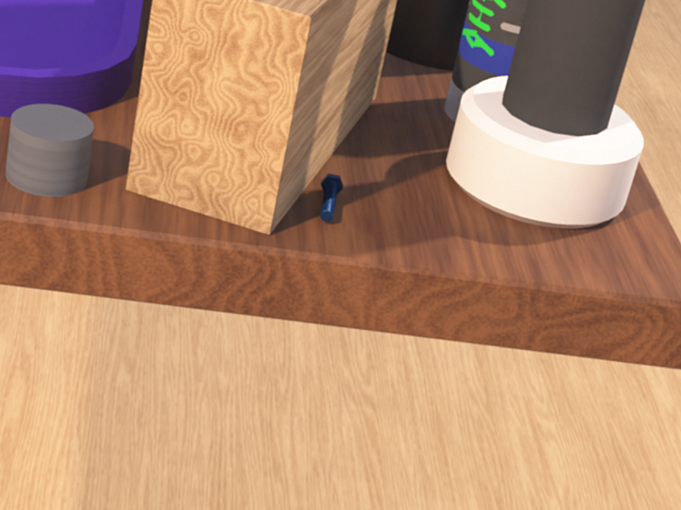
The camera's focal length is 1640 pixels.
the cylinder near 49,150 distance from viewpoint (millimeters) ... 584
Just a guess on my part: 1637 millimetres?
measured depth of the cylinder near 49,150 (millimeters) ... 584
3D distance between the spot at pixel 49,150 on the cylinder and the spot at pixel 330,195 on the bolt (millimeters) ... 108
